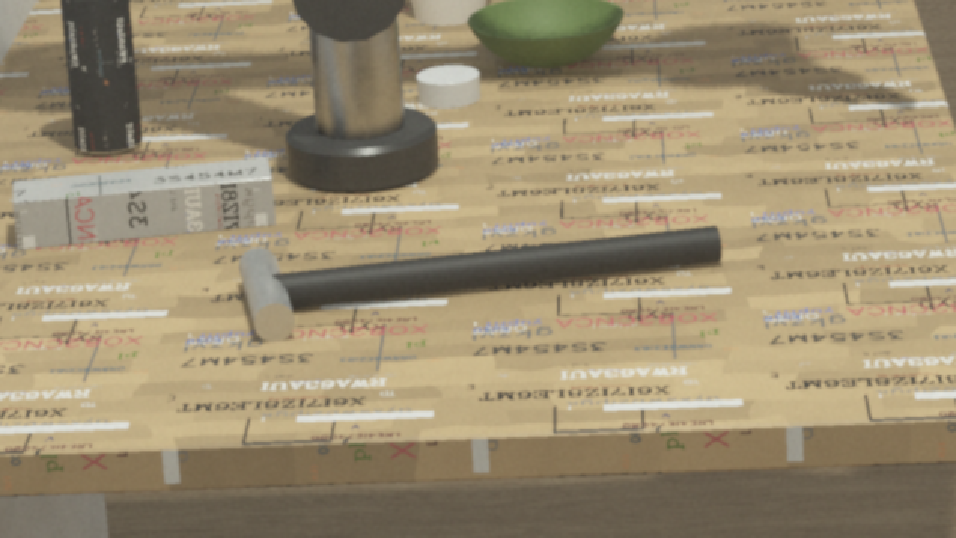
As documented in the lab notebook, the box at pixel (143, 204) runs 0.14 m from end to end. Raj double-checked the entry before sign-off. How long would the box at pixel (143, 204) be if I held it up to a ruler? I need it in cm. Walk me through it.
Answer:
True span = 14.0 cm, as given
So the length is 14.0 cm.
